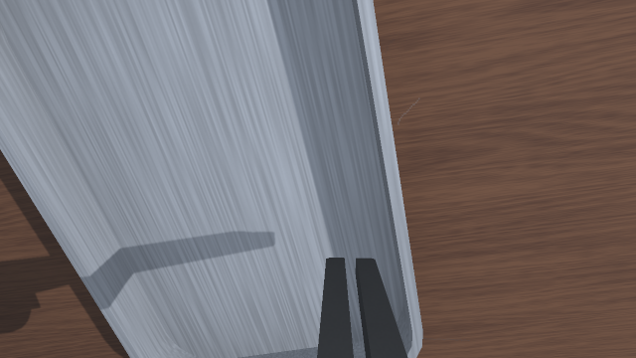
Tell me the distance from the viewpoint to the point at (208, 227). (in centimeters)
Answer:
16.3
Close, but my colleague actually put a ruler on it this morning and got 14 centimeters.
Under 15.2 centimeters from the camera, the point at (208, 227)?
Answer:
Yes.
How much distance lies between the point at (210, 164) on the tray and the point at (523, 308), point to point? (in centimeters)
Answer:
15.2
